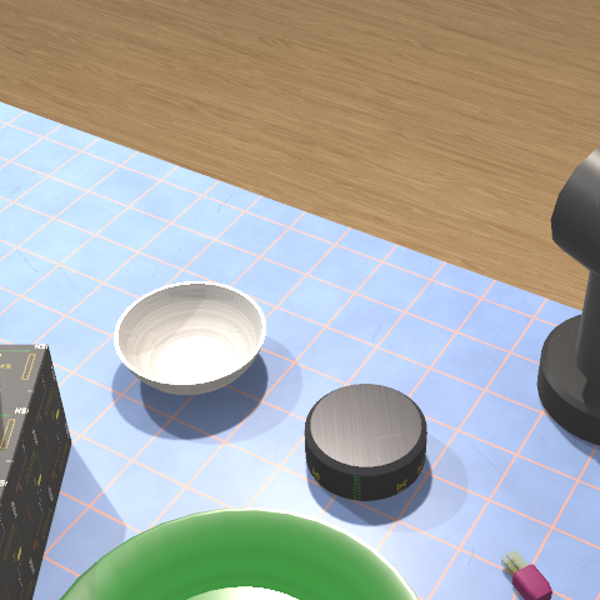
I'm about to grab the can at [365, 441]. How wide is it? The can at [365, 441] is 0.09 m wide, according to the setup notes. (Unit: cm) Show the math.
Real size ≈ 9.0 cm, as given
So the width is 9.0 cm.
